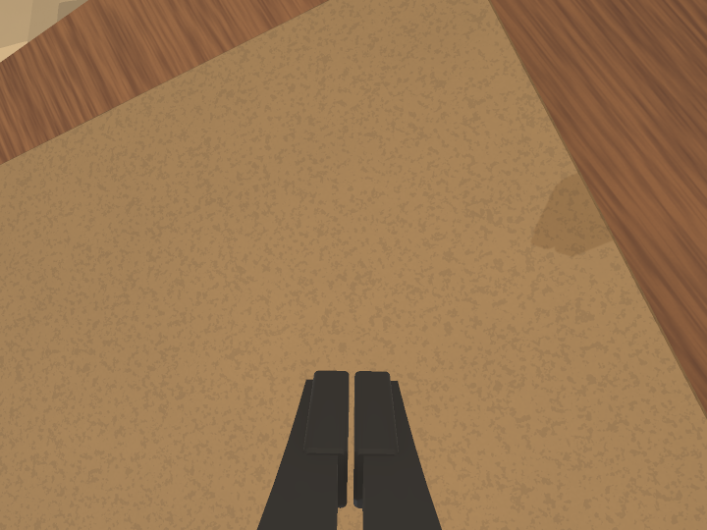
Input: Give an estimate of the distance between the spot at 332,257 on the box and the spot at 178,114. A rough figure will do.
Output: ~6 centimetres
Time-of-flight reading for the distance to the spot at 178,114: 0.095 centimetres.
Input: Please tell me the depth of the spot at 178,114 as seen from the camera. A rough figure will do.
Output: That 0.095 centimetres doesn't fit this picture. I'd estimate 15 centimetres.
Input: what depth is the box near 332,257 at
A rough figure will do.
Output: ~13 centimetres
